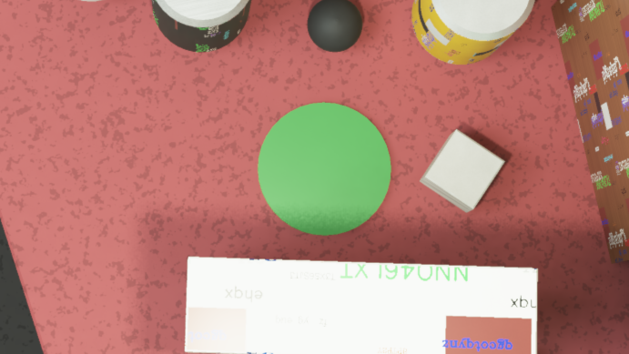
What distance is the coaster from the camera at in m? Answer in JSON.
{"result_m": 1.46}
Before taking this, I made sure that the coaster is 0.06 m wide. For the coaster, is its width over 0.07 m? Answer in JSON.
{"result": false}
